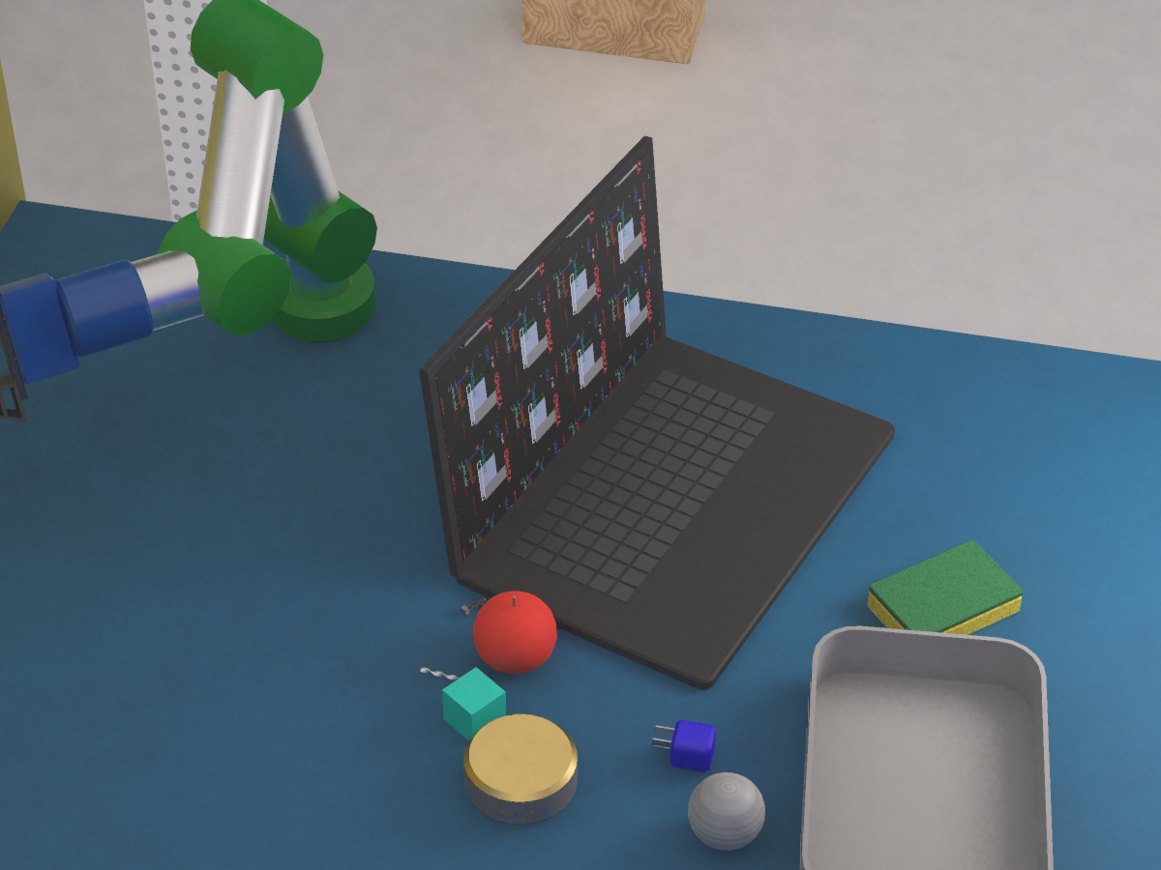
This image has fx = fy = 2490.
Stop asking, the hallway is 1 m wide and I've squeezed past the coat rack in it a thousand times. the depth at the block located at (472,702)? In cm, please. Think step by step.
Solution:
Real size: about 4.9 cm
Edges: (446, 721), (497, 686)
Size in the image = sqrt((497 - 446)^2 + (721 - 686)^2) = 62 px
Depth = focal length * real size / size in the image = 2490 * 4.9 / 62 = 196.8 cm
